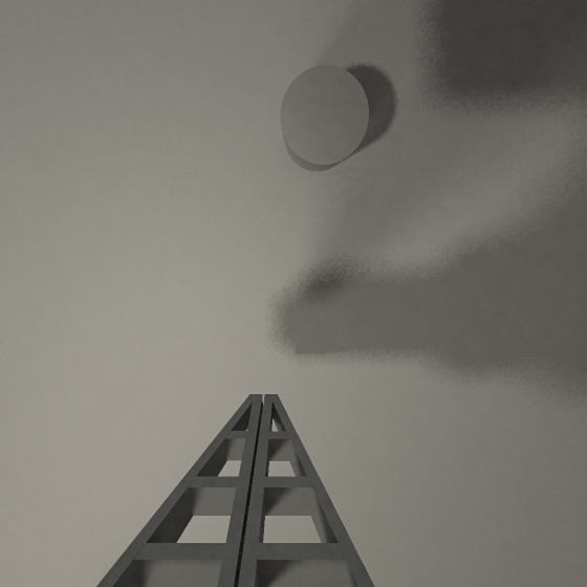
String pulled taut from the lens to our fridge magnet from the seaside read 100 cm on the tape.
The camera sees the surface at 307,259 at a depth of 13 cm.
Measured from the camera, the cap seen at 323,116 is 9 cm away.
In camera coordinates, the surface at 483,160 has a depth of 12 cm.
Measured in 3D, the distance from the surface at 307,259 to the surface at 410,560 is 19 cm.
